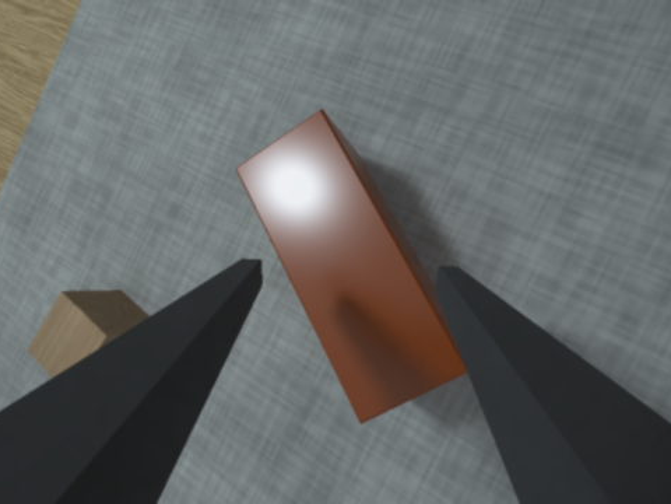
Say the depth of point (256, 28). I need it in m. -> Roughly 0.287 m from the viewpoint.
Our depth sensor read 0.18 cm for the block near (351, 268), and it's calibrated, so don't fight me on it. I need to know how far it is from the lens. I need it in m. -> I think there's been a mix-up: it looks like 0.176 m, not 0.18 cm.
